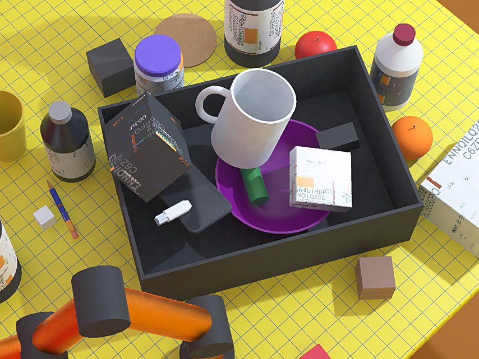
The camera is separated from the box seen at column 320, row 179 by 141 cm.
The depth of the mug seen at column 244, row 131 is 138 cm.
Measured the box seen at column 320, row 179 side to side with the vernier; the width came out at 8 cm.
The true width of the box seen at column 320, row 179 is 8 cm.
